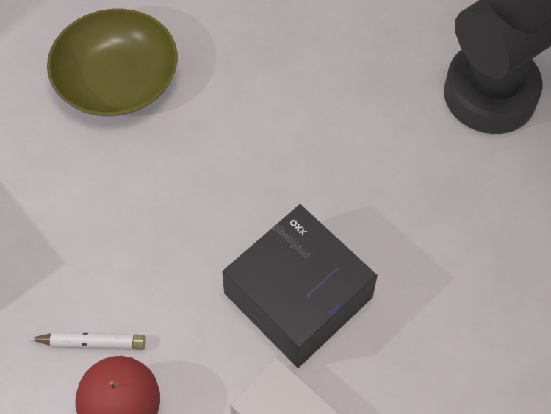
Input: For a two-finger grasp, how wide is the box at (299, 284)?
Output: It's about 9.8 cm across.
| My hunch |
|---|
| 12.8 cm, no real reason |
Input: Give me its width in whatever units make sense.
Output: It's about 9.8 cm across.
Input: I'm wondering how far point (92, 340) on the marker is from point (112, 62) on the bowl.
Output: About 28.8 cm.
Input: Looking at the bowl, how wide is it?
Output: That'd be about 12.5 cm.
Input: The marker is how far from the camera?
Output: Estimated at 85.9 cm.
